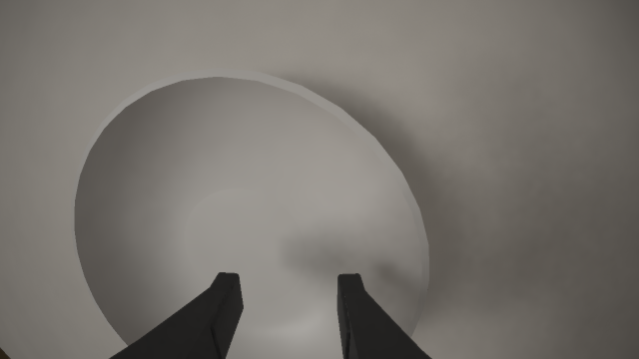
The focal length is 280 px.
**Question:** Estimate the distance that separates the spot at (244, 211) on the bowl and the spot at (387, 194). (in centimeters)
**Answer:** It's about 7 cm.

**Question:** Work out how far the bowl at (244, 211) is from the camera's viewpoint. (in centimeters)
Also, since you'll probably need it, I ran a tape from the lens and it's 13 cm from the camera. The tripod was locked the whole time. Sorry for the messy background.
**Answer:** That's 13 cm.

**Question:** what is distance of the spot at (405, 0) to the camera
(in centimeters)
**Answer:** It's 11.3 cm away.

